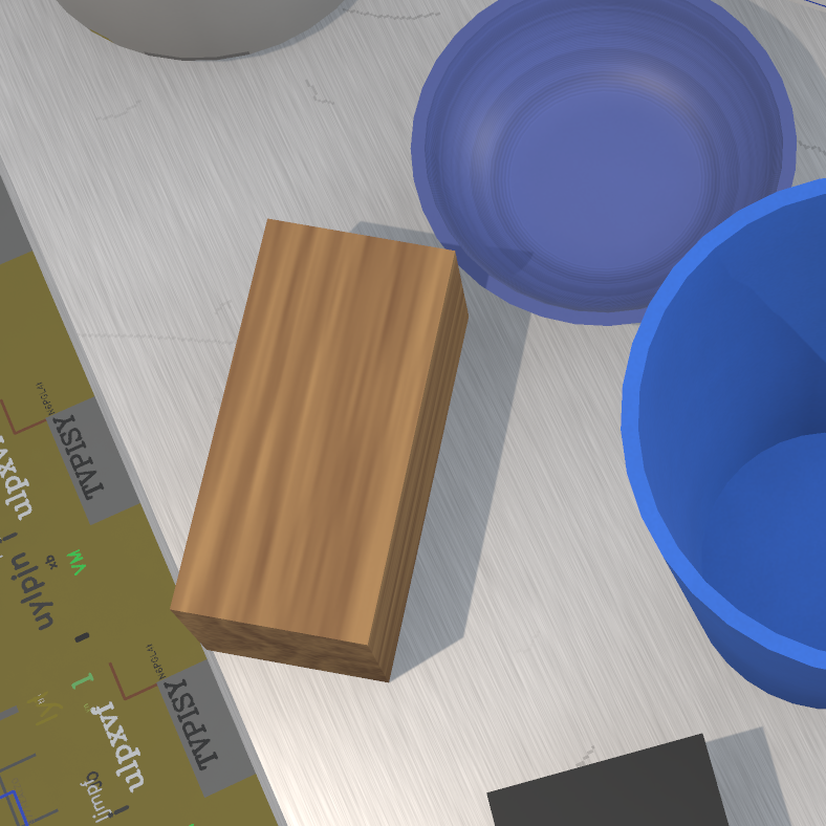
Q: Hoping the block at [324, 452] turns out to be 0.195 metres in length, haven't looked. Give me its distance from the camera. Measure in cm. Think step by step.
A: Actual span ≈ 9.0 cm
Endpoints: (276, 661), (368, 236)
Apparent span = √((368 − 276)² + (661 − 236)²) = 435 px
Focal length ≈ 2320 px
Distance = focal length × actual span / apparent span = 2320 × 9.0 / 435 = 48.0 cm
